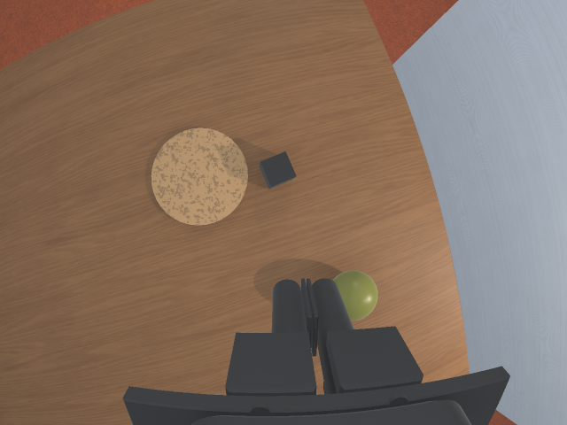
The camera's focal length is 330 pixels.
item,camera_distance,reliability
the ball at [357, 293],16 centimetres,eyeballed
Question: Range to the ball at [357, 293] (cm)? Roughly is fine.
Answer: 31 centimetres

